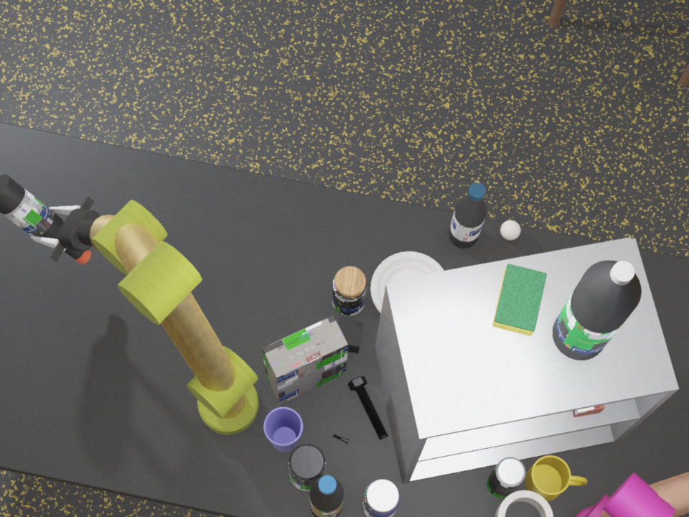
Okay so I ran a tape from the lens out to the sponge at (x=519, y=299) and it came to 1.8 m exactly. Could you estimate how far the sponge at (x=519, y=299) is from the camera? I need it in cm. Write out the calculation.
Depth = 180.0 cm (from the question)
No estimate is needed, so the answer is 180.0 cm.
